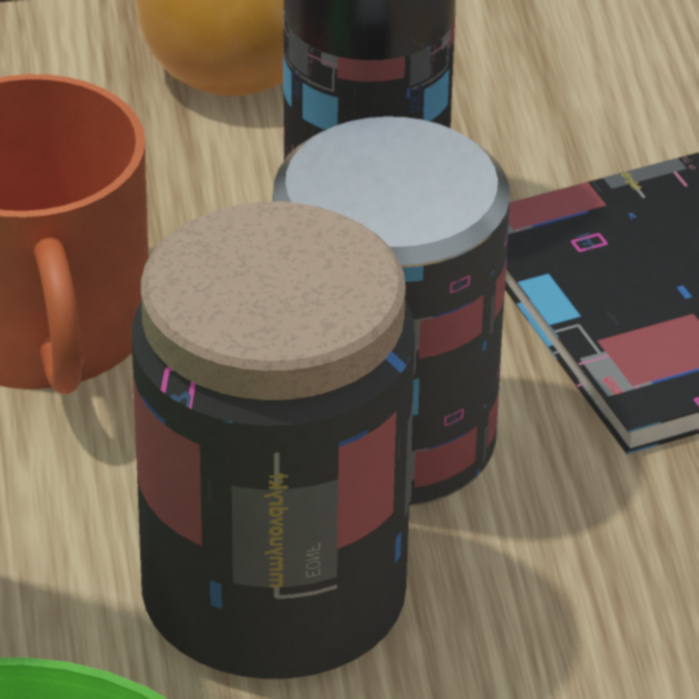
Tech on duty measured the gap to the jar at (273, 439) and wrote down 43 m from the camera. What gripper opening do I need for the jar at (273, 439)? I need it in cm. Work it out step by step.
43 m can't be right, so I'll go by the picture.
Depth: about 100.2 cm
Edges: (136, 440), (411, 440)
Apparent span = 411 - 136 = 275 px
Focal length: about 3360 px
Physical span = depth * apparent span / focal length = 100.2 * 275 / 3360 = 8.2 cm
